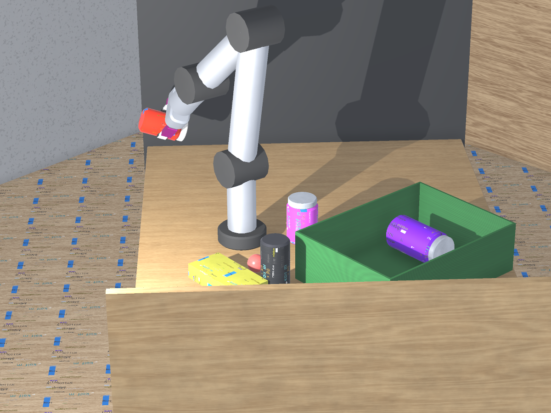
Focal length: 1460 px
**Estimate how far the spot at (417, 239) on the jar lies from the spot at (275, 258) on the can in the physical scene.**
35cm

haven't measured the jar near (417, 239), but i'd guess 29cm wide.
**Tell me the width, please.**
8cm

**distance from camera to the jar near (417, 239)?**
334cm

